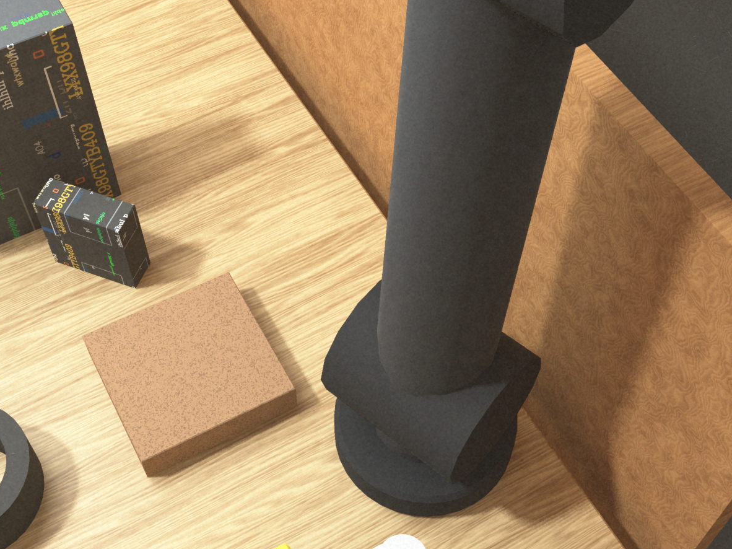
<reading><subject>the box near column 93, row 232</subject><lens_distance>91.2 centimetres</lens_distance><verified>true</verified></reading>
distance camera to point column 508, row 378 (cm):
75.1
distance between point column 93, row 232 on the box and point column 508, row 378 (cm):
36.9
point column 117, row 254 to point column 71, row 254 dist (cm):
5.6
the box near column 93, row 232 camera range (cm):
91.2
